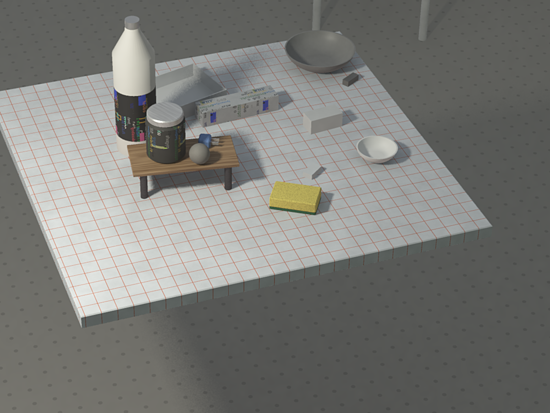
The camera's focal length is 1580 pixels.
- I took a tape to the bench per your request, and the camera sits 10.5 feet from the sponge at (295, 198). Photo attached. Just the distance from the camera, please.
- 10.5 feet
